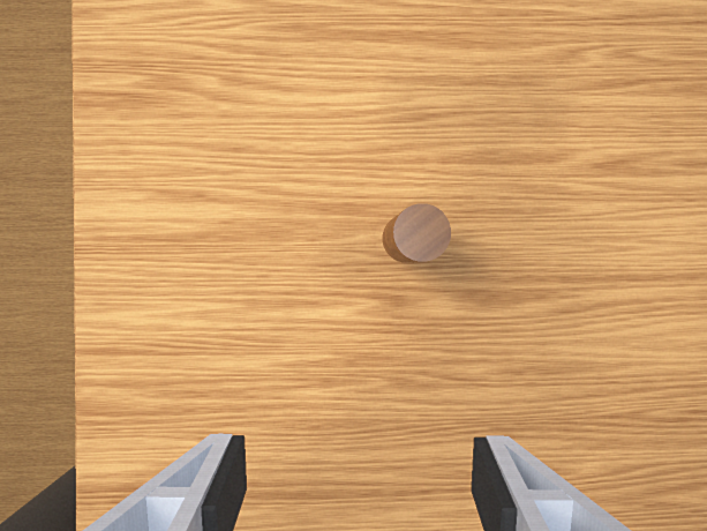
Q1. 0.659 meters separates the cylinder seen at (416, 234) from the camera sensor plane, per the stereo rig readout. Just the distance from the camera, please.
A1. 0.659 meters

